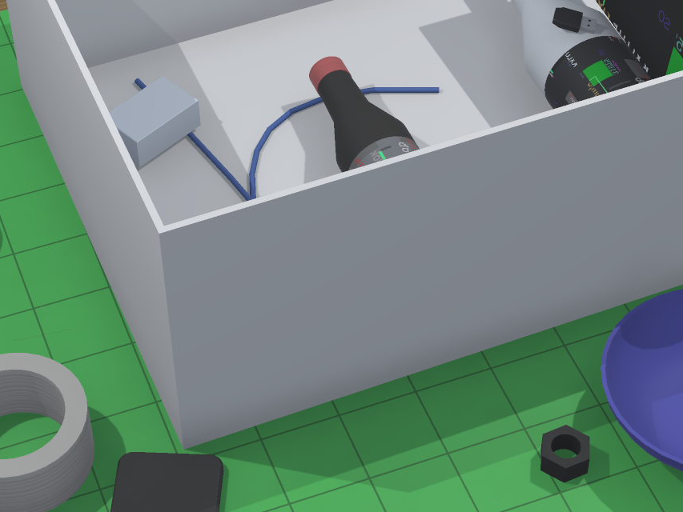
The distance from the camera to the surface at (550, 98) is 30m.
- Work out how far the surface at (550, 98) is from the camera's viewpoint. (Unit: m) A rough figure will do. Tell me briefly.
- Roughly 1.5m. The 30m figure must have the wrong number or unit.
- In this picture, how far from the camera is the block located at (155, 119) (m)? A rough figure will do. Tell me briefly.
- Around 1.5m.
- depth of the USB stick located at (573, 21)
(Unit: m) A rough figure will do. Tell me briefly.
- Roughly 1.5m.
